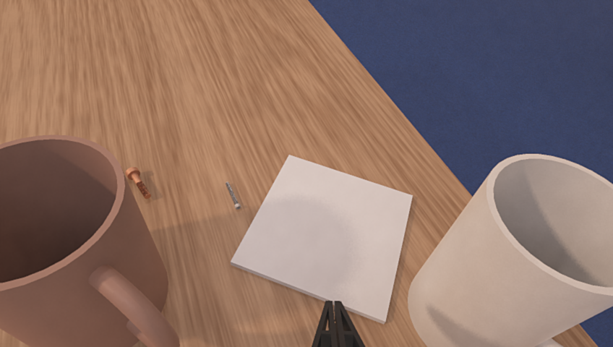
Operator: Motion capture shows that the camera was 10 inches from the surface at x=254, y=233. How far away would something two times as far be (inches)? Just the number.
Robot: 20
